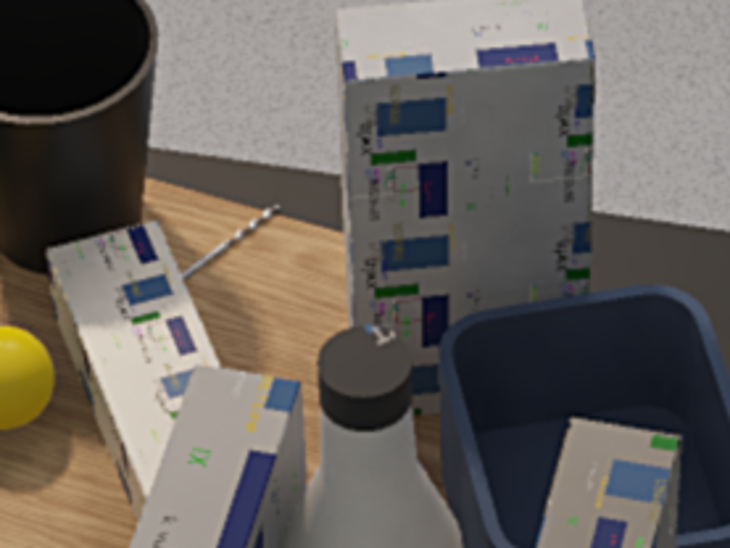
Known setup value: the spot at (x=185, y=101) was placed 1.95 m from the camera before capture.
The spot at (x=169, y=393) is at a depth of 1.11 m.
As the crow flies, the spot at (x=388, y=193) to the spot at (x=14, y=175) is 0.13 m.
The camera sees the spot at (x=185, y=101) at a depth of 1.95 m.
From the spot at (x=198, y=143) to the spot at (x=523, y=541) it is 0.85 m.
